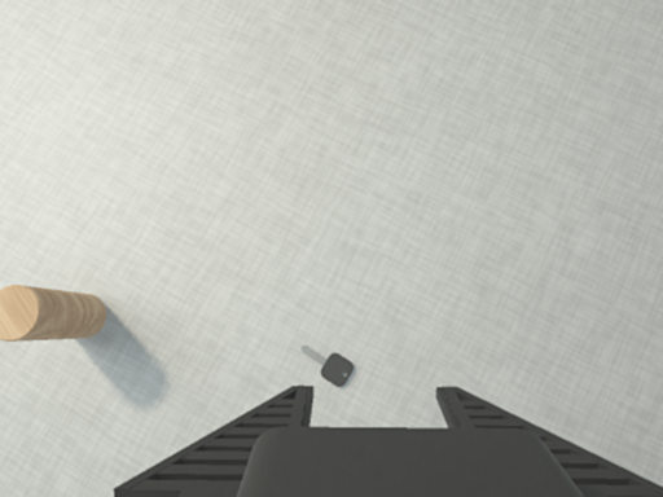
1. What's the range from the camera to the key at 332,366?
37.9 cm
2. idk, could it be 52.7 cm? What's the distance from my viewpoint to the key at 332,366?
37.9 cm
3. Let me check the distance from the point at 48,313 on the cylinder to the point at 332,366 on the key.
21 cm
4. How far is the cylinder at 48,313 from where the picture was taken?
32 cm
